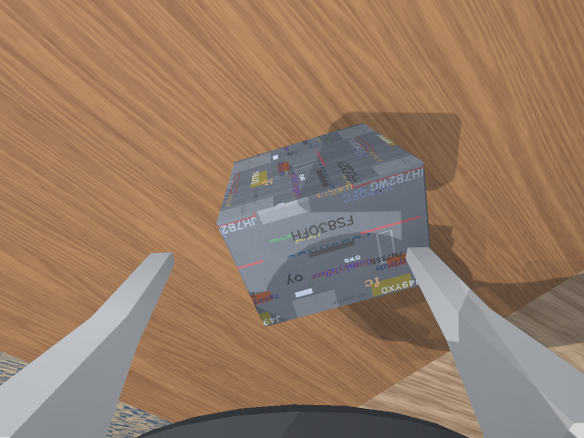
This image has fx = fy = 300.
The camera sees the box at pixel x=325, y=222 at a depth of 10cm.
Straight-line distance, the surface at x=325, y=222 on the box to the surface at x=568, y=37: 15.3cm.
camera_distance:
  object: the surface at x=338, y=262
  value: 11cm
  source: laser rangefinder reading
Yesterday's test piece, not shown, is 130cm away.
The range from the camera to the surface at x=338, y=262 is 11cm.
